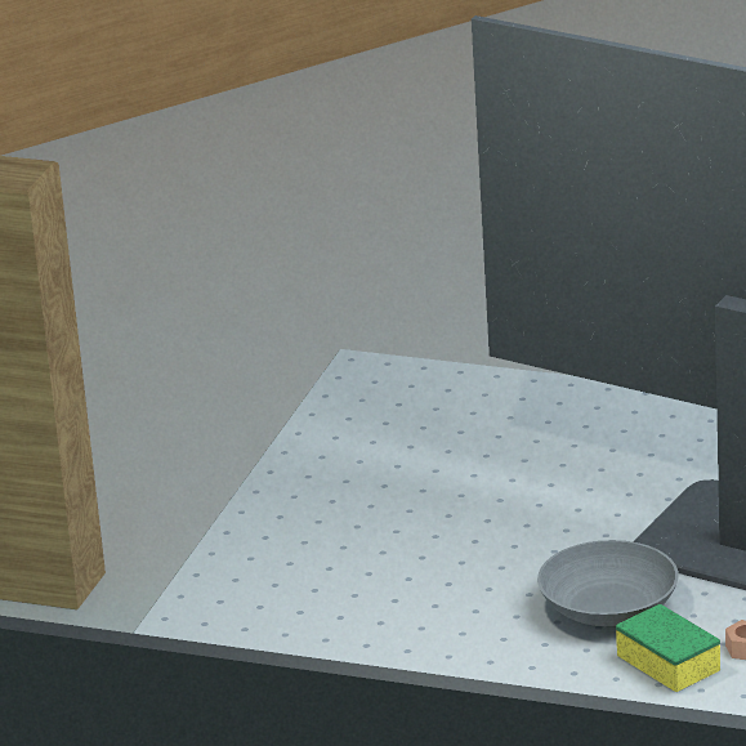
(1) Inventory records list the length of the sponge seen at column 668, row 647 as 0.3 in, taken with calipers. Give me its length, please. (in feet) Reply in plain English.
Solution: That 0.3 in doesn't fit this picture. I'd estimate 0.3 ft.
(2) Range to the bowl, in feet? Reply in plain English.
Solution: Roughly 12.6 ft from the viewpoint.
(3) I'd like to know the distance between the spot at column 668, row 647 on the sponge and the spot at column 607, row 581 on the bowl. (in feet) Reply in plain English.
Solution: I'd say 0.6 ft.
